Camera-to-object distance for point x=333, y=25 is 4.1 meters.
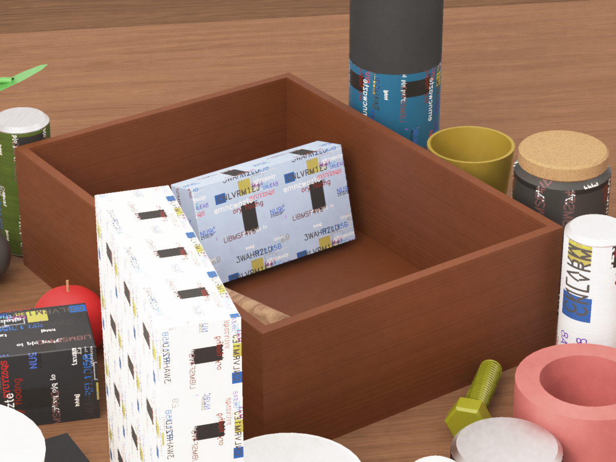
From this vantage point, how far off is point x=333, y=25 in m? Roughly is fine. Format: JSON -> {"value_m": 4.1}
